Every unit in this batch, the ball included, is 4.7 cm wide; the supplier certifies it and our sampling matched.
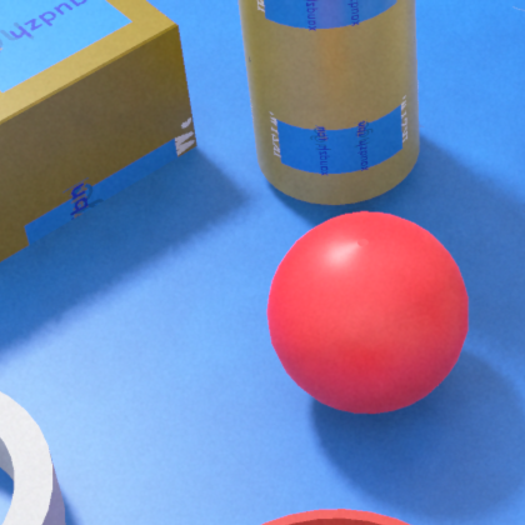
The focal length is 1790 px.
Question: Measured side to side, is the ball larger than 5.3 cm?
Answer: no

